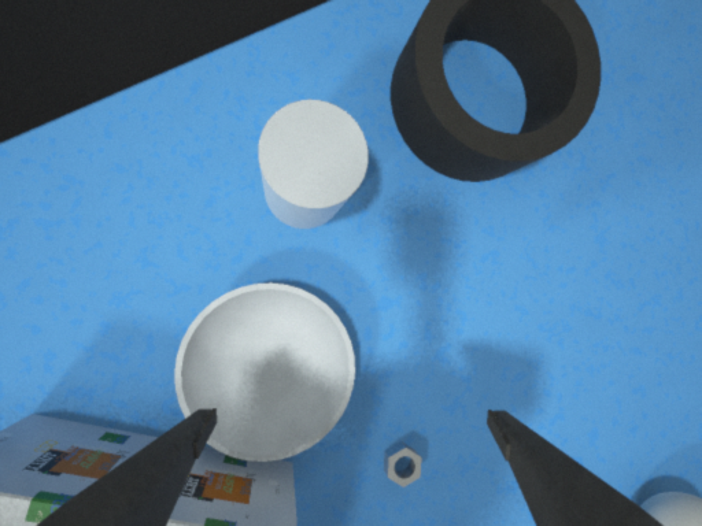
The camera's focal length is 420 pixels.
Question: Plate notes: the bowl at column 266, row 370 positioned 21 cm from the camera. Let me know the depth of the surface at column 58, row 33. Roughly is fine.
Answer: Around 55 cm

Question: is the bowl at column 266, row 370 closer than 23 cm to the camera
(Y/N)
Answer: Y

